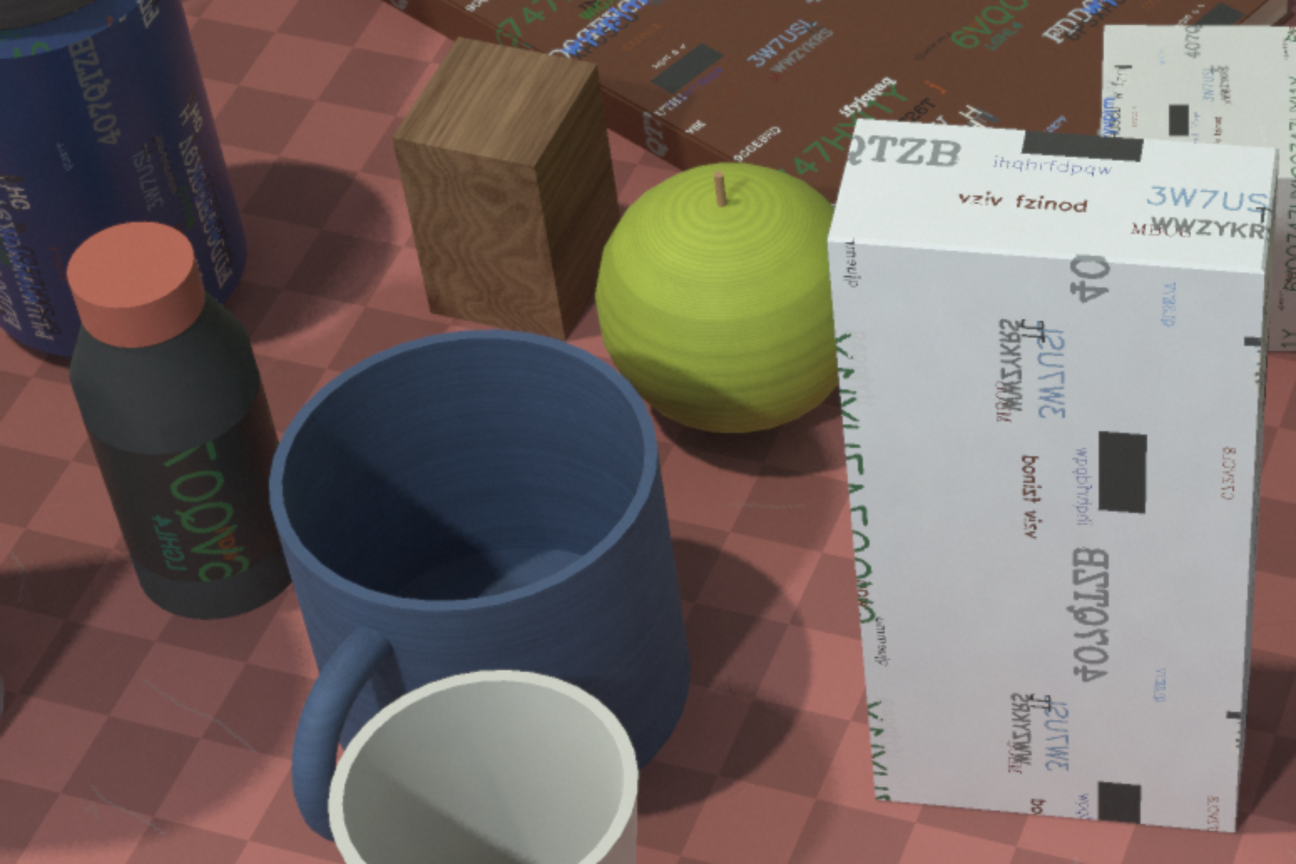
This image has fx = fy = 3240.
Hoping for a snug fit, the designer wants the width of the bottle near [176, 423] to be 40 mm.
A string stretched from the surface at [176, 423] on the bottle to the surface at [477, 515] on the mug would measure 85 mm.
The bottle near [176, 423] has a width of 44 mm.
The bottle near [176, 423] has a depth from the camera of 786 mm.
